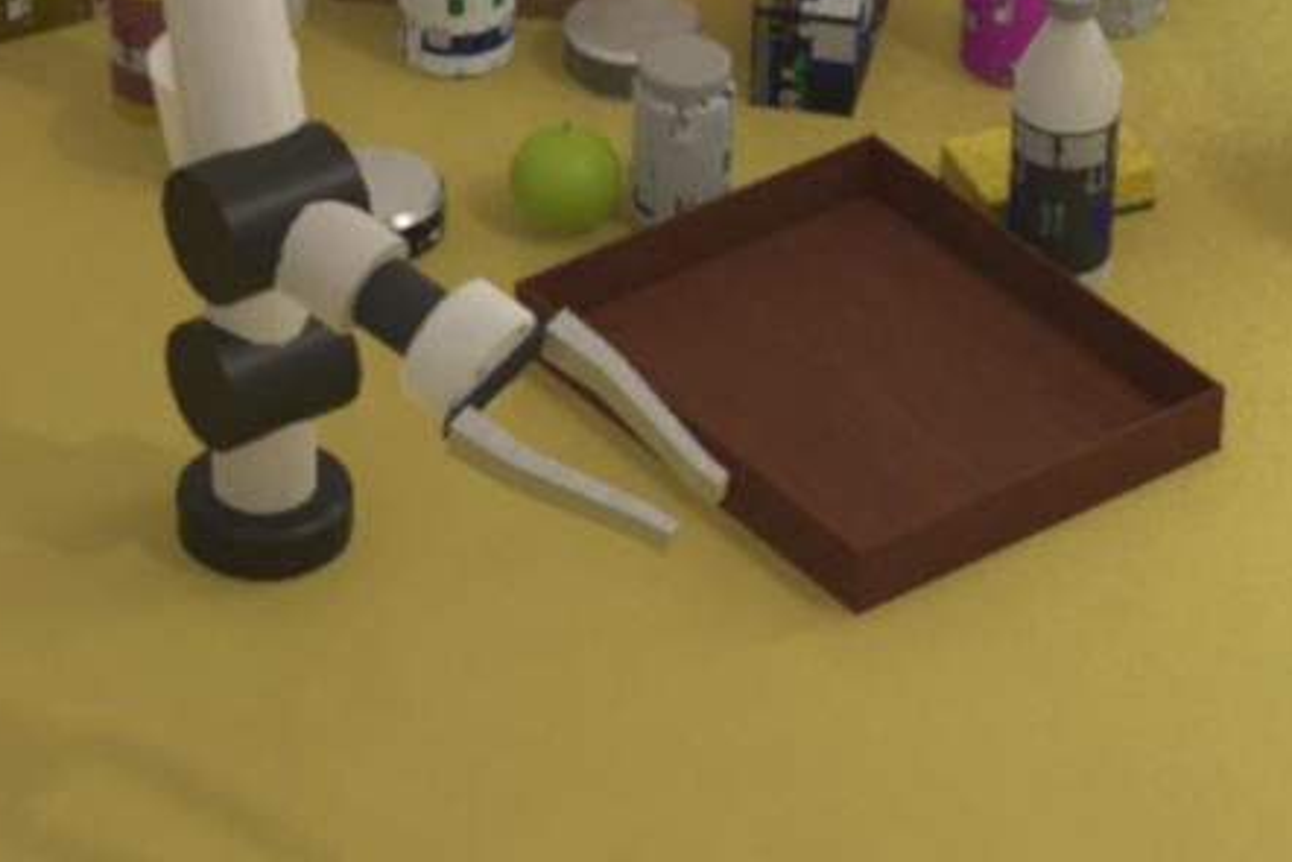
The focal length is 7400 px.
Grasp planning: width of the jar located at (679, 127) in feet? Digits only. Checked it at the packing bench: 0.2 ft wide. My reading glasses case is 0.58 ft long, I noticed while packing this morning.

0.2

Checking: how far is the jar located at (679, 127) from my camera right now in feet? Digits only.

14.9

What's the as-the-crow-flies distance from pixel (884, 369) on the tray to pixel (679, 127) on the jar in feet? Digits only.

0.7

